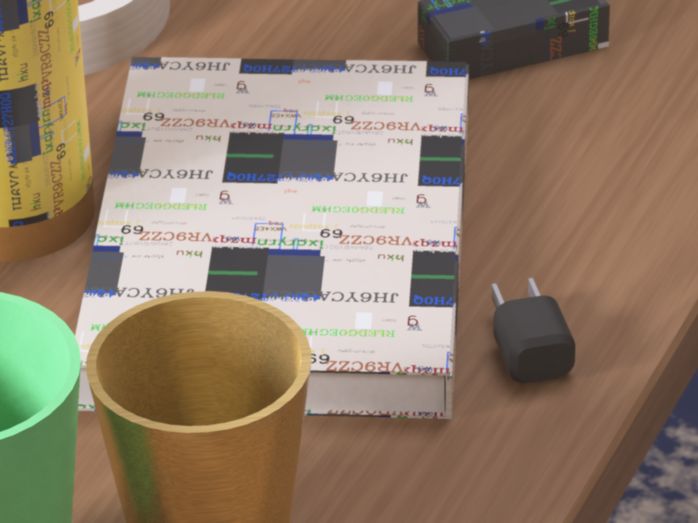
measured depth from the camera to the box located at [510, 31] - 1.205 metres.
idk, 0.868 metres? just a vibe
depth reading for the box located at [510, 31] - 1.205 metres.
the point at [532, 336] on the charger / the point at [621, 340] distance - 0.042 metres.
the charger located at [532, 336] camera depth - 1.058 metres.
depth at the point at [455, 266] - 1.09 metres.
